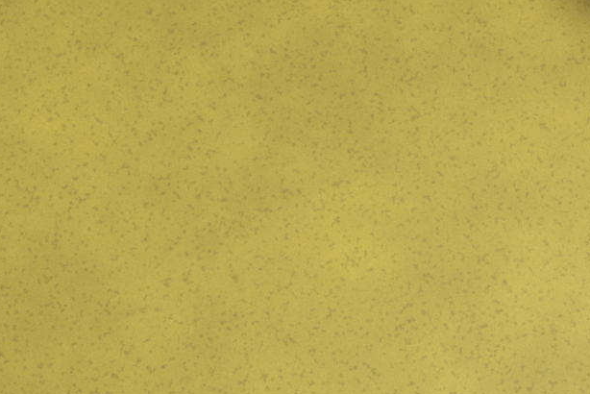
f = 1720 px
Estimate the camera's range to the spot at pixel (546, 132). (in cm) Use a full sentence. Along the camera's viewing axis, the spot at pixel (546, 132) is 75.9 centimetres out.
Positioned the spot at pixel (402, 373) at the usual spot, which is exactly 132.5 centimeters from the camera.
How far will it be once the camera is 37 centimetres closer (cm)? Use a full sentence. It works out to 95.5 centimetres.
